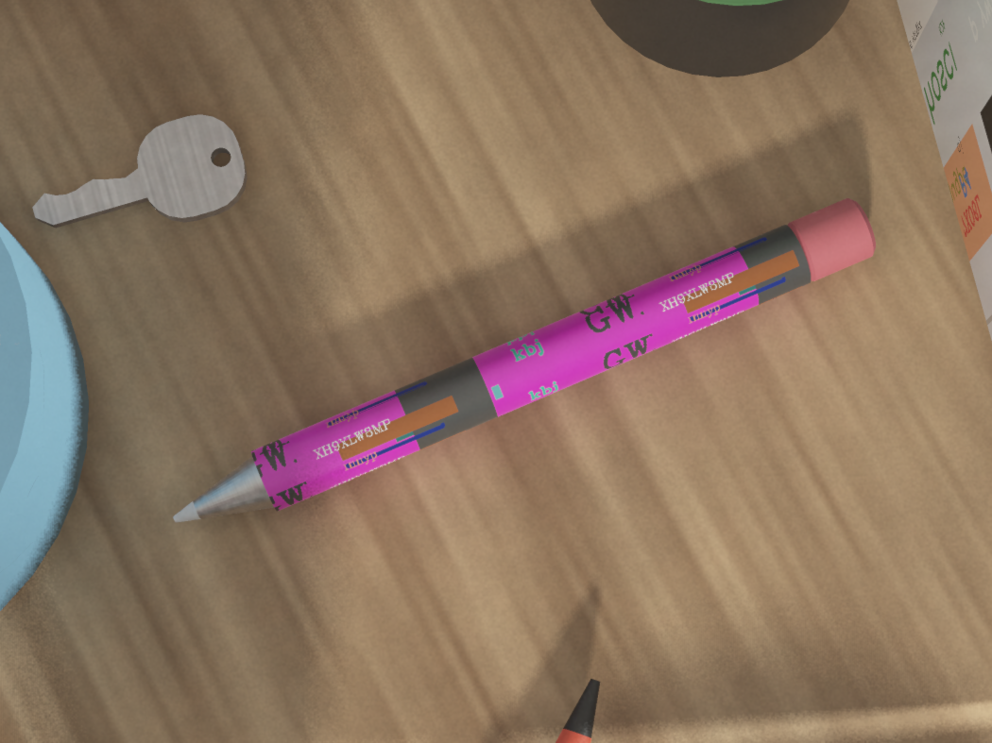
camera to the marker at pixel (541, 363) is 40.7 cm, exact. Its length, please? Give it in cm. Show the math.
Distance = 40.7 cm, as given
Edges: (174, 519), (868, 222)
Span in the image = sqrt((868 - 174)**2 + (519 - 222)**2) = 755 px
Focal length ~ 2100 px
True span = distance * span in the image / focal length = 40.7 * 755 / 2100 = 14.6 cm
